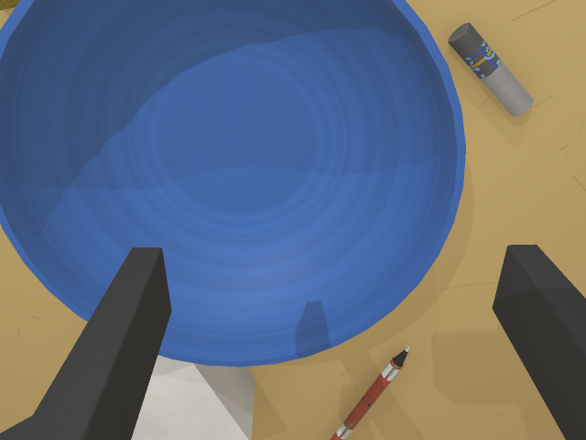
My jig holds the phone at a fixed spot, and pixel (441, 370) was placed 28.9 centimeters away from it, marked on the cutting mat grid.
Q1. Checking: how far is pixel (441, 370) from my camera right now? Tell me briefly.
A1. Measured from the camera, pixel (441, 370) is 28.9 centimeters away.

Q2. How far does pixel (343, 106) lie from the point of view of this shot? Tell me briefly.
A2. Along the camera's viewing axis, pixel (343, 106) is 20.8 centimeters out.

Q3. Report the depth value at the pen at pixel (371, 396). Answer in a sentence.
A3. The distance between the lens and the pen at pixel (371, 396) is 28.8 centimeters.

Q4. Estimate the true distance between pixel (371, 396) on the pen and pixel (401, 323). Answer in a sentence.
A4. Measured in 3D, the distance from pixel (371, 396) on the pen to pixel (401, 323) is 5.1 centimeters.

